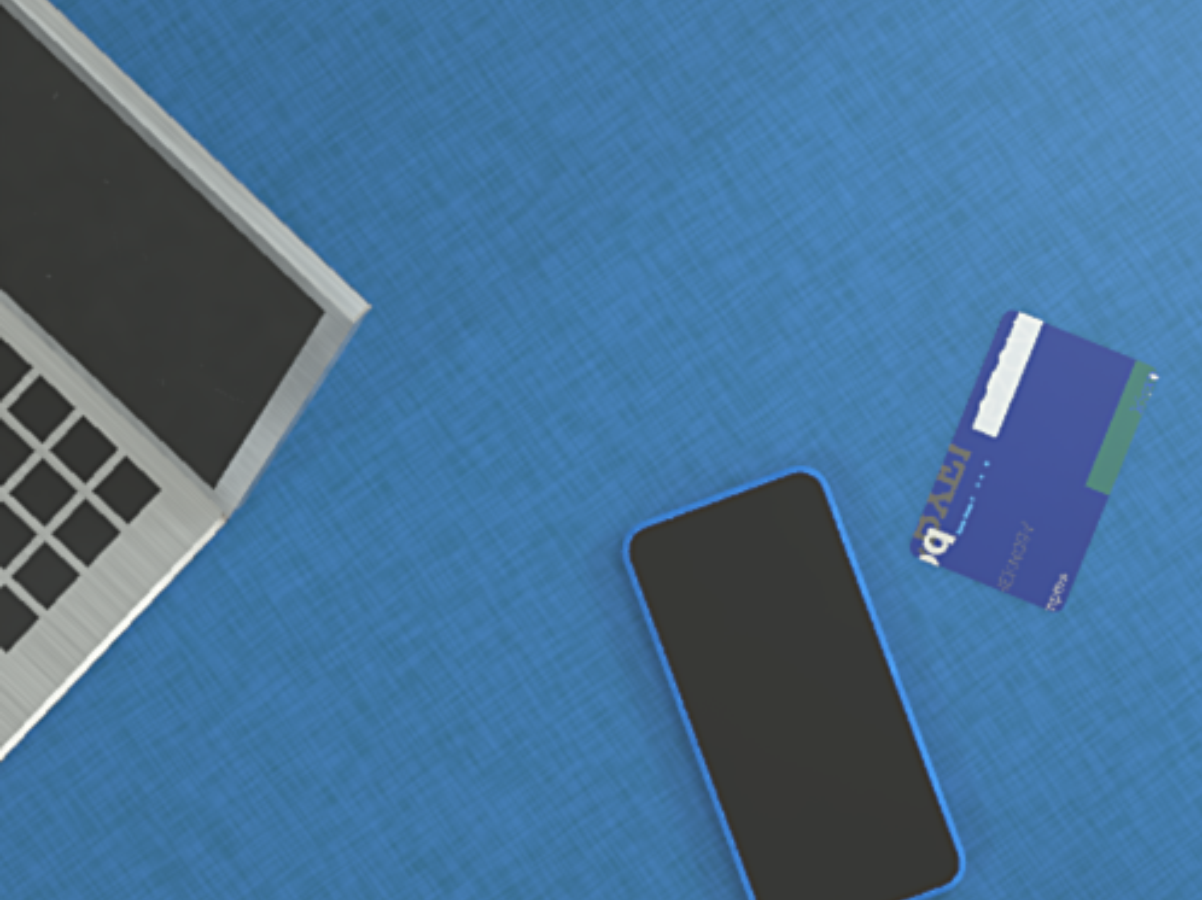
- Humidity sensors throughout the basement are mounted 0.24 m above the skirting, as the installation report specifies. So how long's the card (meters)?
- My estimate is 0.09 m.
